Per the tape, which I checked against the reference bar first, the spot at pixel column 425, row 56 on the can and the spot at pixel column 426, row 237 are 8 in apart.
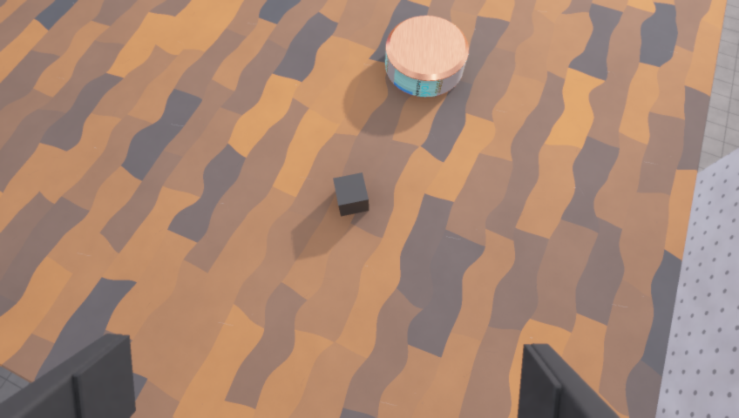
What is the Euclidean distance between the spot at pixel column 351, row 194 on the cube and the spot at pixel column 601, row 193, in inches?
roughly 10 in

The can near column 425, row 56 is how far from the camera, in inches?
roughly 18 in

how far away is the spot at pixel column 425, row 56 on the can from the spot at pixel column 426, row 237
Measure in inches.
8 in

